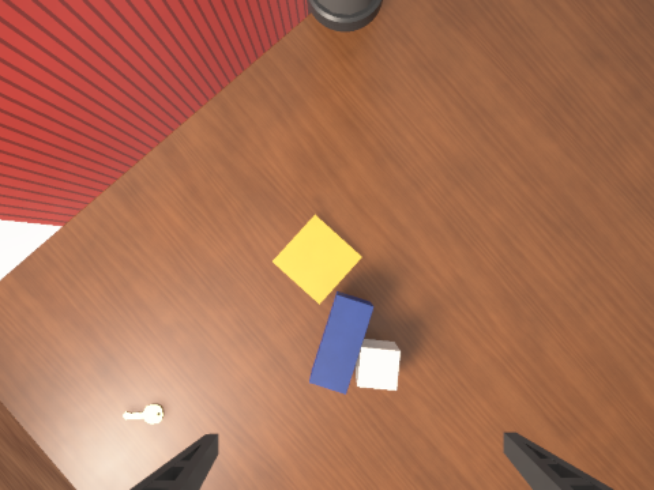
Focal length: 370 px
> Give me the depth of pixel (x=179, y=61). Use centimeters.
65.7 centimetres.
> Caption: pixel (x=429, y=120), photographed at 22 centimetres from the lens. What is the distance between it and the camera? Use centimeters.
22 centimetres.
